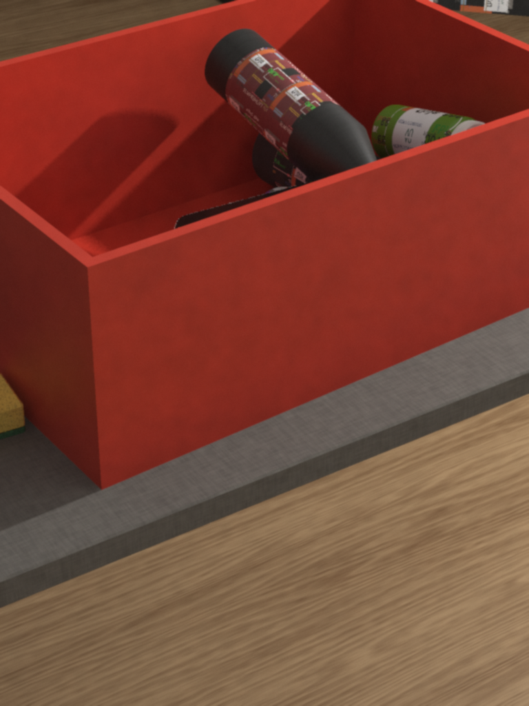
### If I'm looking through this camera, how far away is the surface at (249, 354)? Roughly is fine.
Approximately 5 ft.

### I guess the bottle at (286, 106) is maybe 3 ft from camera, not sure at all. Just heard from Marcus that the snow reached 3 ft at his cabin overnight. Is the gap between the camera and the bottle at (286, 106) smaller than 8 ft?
Yes

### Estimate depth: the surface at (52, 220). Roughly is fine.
Somewhere near 6 ft.

